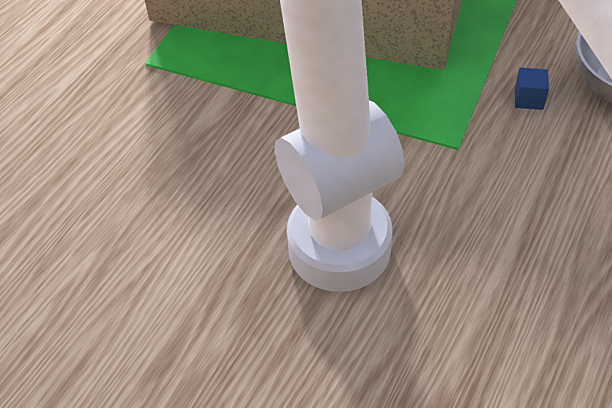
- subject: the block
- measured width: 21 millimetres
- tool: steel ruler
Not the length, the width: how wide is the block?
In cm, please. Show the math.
Actual span = 2.1 cm (from the question)
No estimate is needed, so the answer is 2.1 cm.
